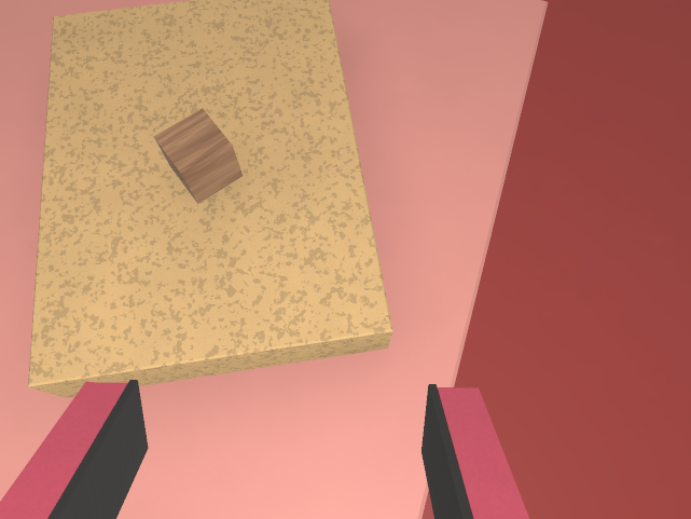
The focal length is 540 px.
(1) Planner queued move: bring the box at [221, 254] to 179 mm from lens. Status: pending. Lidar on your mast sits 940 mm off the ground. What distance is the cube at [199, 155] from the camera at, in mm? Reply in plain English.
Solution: It's 238 mm away.
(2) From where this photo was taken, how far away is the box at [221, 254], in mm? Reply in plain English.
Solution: It's roughly 247 mm from the lens.
